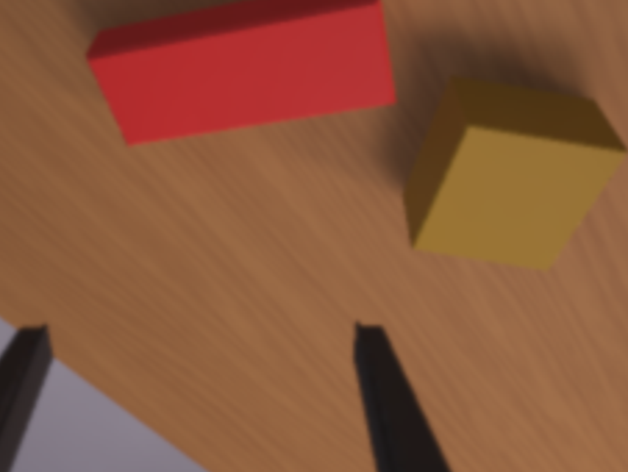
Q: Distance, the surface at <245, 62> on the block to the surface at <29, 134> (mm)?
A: 90
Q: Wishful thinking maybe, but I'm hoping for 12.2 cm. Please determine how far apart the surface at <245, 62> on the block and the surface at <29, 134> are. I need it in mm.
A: 90
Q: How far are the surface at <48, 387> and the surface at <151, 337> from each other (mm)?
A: 1391
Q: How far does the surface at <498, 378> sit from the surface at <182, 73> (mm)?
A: 210
